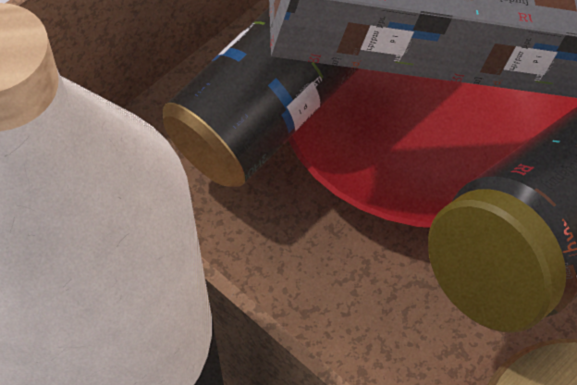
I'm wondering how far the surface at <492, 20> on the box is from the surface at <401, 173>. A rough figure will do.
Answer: about 14 cm
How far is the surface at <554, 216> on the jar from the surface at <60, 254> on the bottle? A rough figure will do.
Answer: about 24 cm
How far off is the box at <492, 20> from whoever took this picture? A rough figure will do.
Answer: about 56 cm
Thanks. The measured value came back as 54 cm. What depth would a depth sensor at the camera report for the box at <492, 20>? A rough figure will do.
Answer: 54 cm
